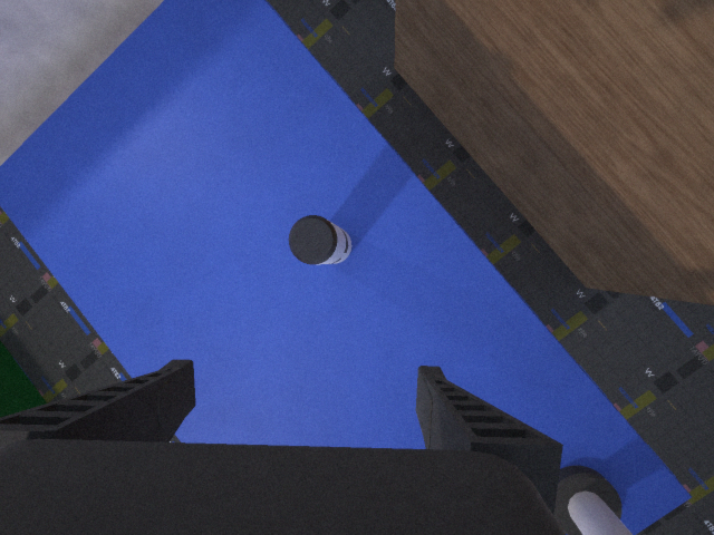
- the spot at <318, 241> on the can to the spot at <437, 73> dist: 87.8 cm.
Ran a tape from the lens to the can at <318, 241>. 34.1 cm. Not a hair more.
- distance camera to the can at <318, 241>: 34.1 cm.
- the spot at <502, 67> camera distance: 71.6 cm.
